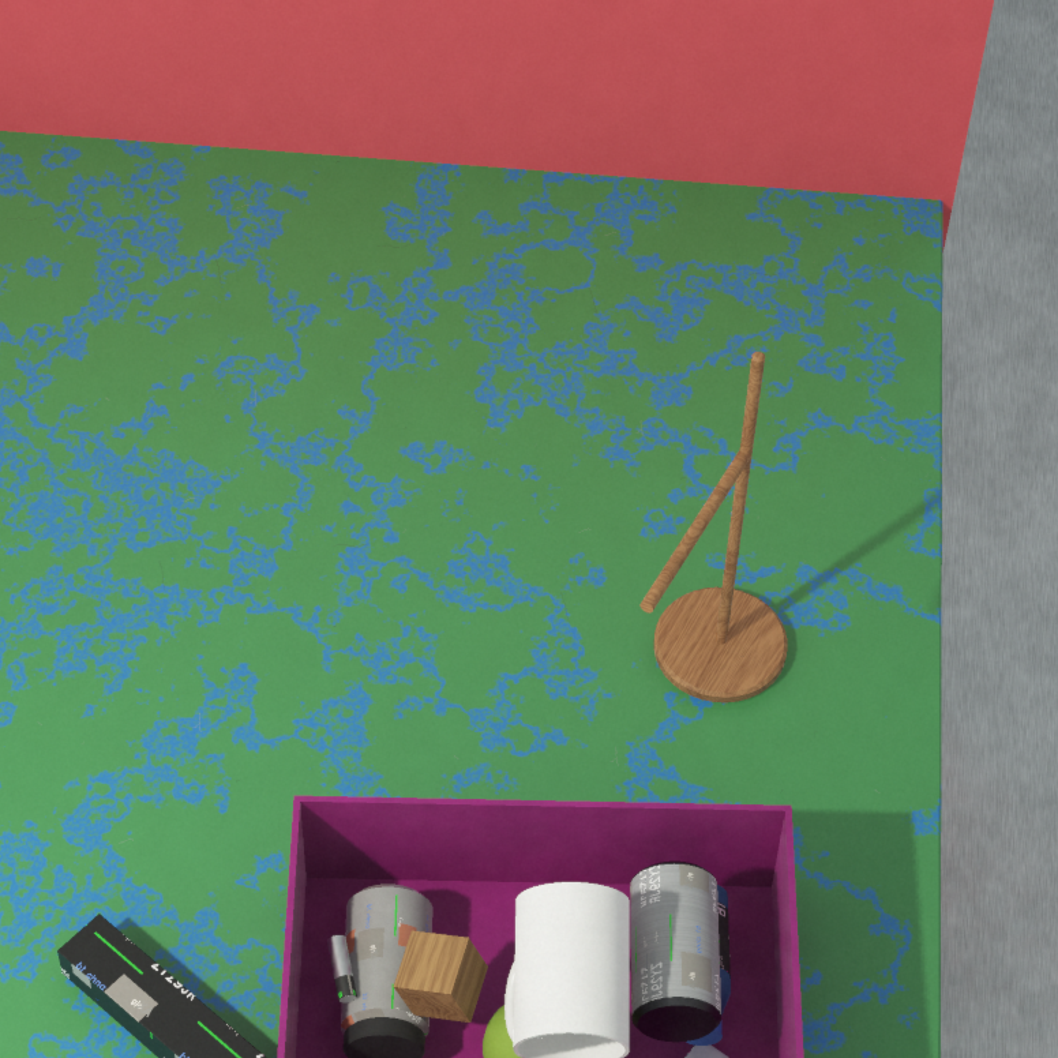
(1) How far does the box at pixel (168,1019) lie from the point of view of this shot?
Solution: ~226 cm
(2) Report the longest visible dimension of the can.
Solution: ~13 cm
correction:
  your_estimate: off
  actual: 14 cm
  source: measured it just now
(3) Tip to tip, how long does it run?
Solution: 14 cm
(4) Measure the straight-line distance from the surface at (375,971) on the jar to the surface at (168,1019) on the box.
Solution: ~17 cm
